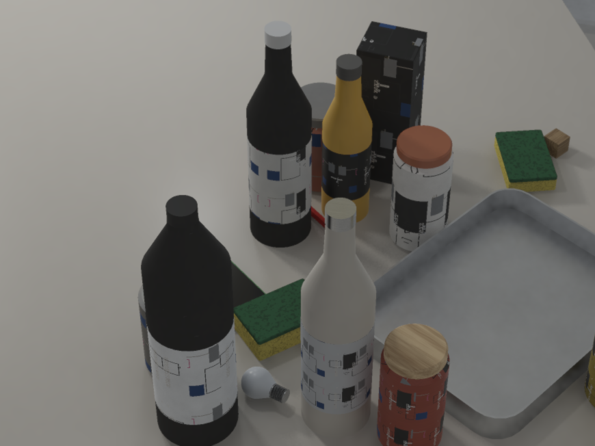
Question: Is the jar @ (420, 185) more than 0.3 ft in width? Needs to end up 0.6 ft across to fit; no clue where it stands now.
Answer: No.

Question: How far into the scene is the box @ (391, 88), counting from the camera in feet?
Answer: 5.6 ft.

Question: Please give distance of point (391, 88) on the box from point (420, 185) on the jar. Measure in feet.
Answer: 0.5 ft.

